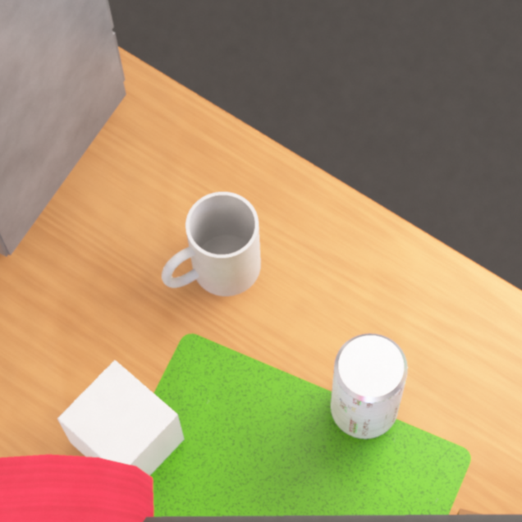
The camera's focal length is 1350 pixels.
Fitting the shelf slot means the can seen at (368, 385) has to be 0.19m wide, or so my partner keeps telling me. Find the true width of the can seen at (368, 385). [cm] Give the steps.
Distance from the camera ≈ 121.1 cm
Edge pixels: (333, 378), (401, 393)
Apparent span = √((401 - 333)² + (393 - 378)²) = 70 px
Actual span = distance from the camera × apparent span / focal length = 121.1 × 70 / 1350 = 6.3 cm
